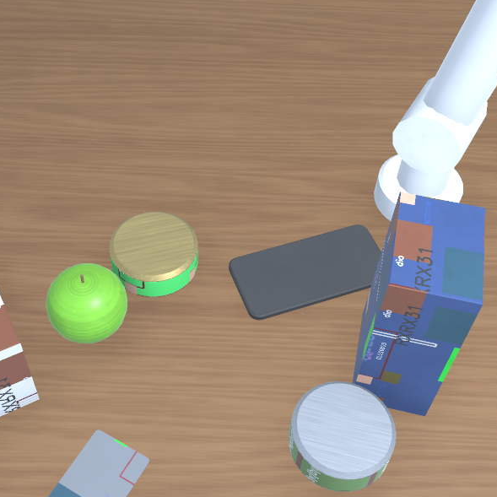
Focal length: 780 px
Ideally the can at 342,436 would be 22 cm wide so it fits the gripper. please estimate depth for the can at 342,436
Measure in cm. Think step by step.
Real size: about 8.3 cm
Opposite edges: (293, 413), (389, 459)
Size in pixels = sqrt((389 - 293)^2 + (459 - 413)^2) = 106 px
Distance = focal length * real size / size in pixels = 780 * 8.3 / 106 = 61.1 cm
